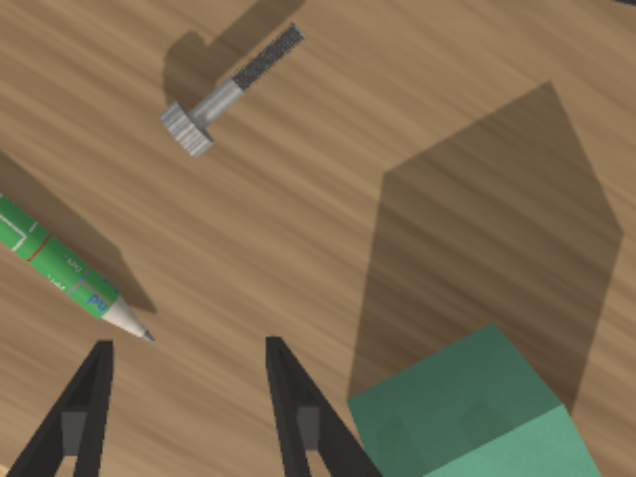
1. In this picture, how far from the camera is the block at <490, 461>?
About 179 millimetres
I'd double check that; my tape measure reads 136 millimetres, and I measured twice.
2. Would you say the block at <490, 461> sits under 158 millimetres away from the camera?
Yes
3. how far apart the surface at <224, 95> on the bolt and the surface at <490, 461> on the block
About 67 millimetres
